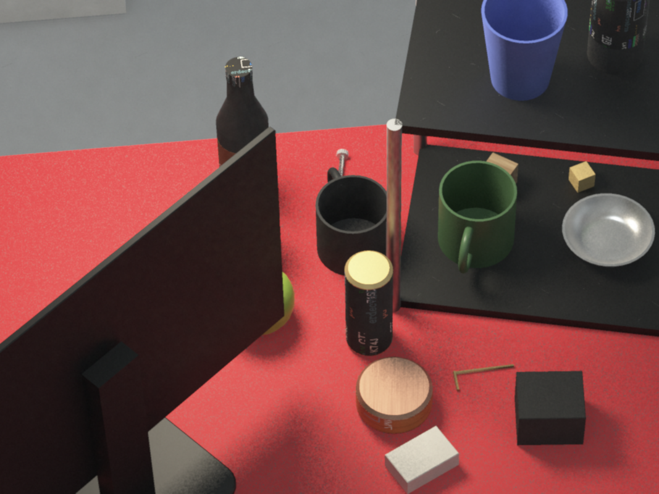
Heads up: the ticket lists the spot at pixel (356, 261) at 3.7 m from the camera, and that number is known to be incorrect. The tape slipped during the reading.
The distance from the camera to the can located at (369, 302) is 2.98 m.
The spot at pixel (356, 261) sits 2.98 m from the camera.
